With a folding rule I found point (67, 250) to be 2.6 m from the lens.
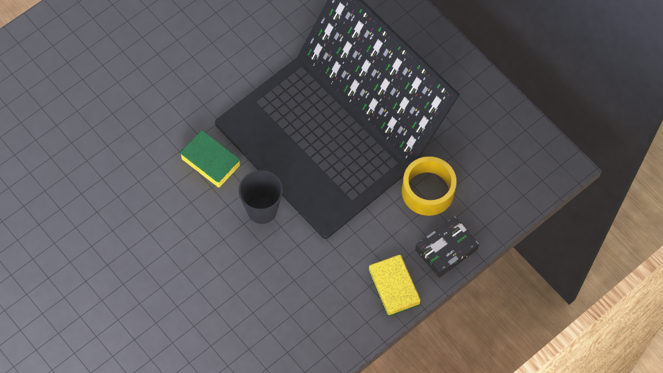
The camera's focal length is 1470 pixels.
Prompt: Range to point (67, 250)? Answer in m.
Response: 2.6

